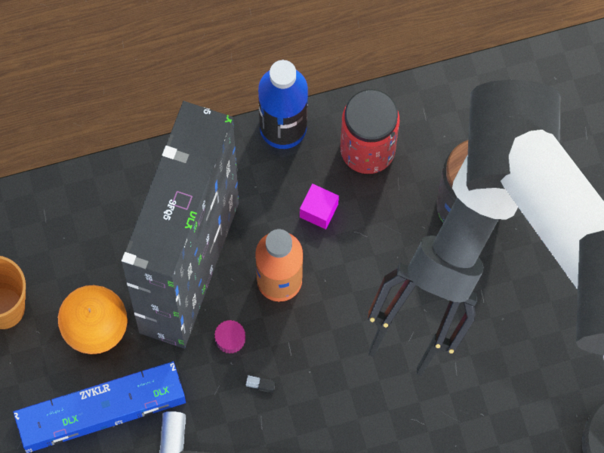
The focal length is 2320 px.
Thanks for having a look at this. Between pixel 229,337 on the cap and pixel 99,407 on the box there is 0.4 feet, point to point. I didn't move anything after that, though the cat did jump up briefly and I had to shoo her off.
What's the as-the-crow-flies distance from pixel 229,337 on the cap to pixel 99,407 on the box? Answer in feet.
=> 0.4 feet
